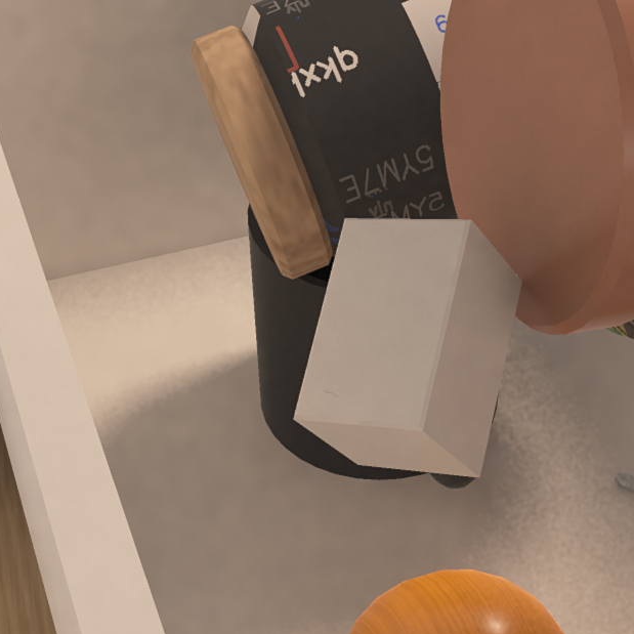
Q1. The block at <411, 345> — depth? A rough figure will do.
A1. It's 25 centimetres away.

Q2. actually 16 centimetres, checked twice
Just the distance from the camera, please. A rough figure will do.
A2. 16 centimetres, going by the figure you gave.

